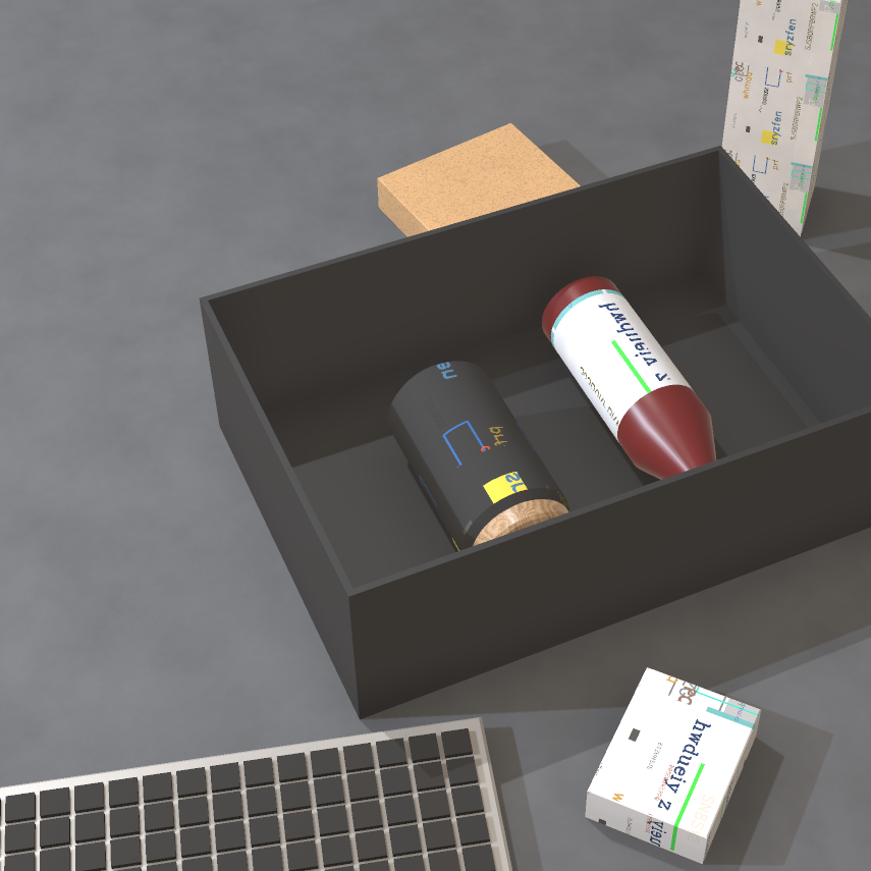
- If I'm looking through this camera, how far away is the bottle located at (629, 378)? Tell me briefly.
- Estimated at 115.4 cm.
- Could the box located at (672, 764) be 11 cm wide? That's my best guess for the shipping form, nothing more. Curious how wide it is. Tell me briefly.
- About 7.2 cm.
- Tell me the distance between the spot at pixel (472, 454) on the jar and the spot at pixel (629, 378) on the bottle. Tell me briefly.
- 13.1 cm
